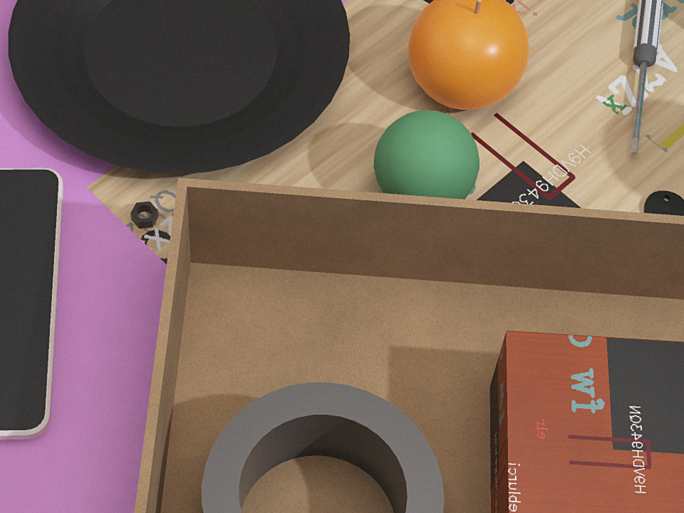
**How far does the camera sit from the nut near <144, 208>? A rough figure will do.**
Around 76 centimeters

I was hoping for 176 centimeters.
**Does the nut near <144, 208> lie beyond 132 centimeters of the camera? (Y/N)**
N

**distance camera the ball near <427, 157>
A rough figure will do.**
Around 73 centimeters

